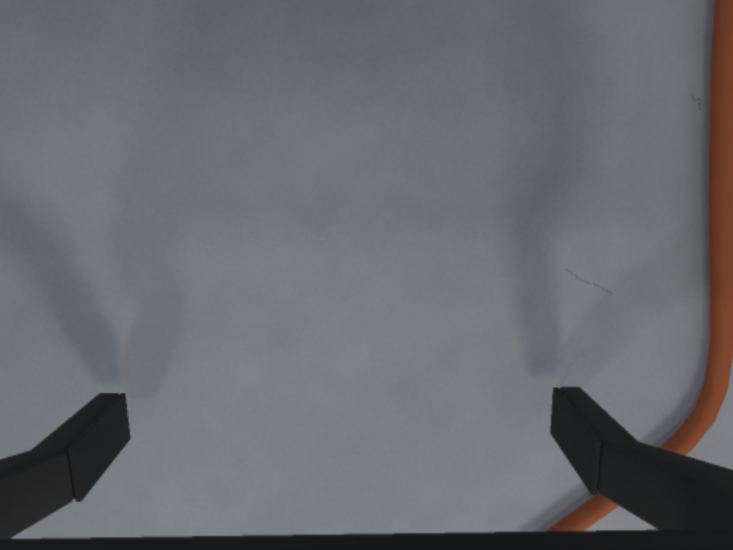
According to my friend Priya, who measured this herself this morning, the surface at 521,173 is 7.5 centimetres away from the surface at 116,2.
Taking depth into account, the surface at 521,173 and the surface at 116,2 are 7.5 centimetres apart.
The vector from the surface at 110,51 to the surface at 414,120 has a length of 5.3 centimetres.
